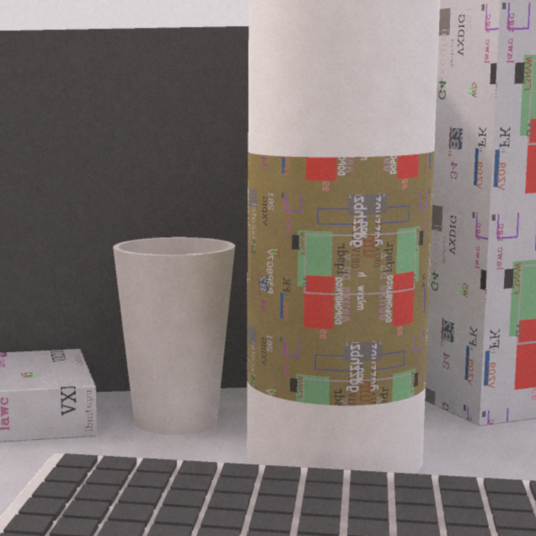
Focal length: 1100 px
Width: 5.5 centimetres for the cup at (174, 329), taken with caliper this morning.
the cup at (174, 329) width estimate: 5.5 centimetres
